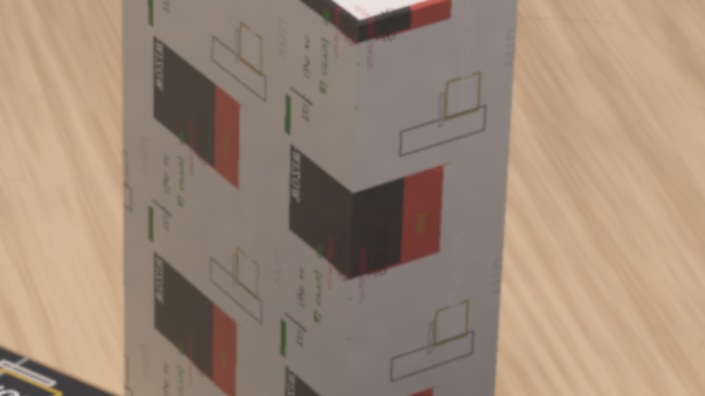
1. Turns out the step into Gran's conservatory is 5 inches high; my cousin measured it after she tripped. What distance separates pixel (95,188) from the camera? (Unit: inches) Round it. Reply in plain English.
Pixel (95,188) sits about 39 inches away.
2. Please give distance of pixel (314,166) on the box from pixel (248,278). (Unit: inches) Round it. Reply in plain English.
About 2 inches apart.
